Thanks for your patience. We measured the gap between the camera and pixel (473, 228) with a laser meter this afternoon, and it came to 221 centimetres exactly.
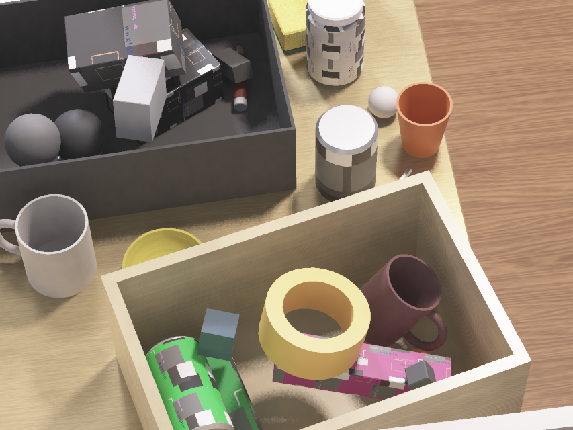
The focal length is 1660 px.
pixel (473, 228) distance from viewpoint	221 centimetres
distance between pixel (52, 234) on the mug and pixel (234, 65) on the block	24 centimetres
